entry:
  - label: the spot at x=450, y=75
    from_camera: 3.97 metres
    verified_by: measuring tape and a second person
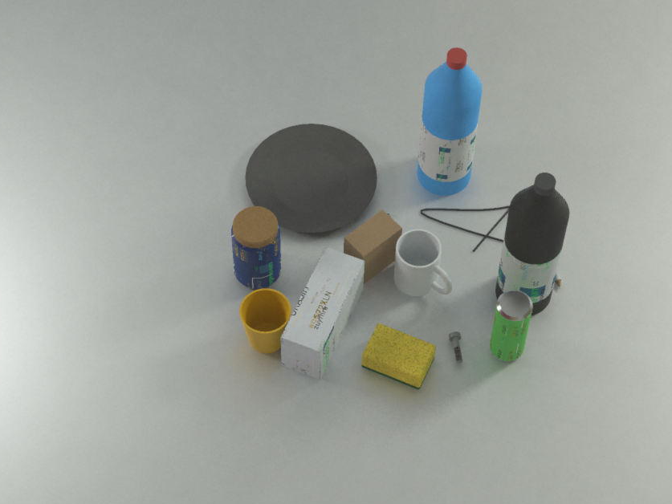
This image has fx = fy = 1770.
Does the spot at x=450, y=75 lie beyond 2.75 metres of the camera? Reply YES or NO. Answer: YES
